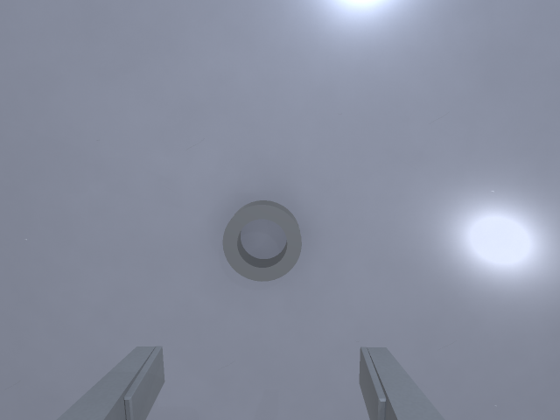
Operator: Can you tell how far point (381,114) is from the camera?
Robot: roughly 0.247 m
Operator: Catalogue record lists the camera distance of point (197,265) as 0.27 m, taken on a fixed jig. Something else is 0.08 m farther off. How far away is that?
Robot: 0.35 m
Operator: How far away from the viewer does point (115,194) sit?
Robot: roughly 0.262 m
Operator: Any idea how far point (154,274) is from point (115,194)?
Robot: roughly 0.062 m
